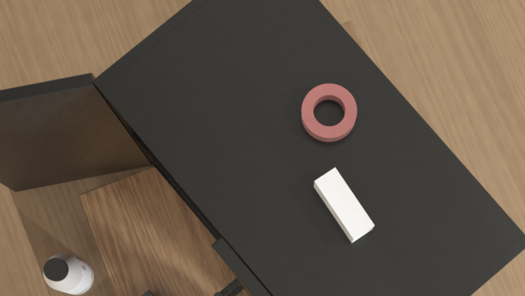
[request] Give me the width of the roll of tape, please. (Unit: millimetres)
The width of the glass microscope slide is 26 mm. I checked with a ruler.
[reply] Around 55 mm, I'd say.
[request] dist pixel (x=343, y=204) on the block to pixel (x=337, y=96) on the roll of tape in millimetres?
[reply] Just about 112 mm.
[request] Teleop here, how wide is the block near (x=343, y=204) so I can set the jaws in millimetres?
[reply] Looks like 28 mm.
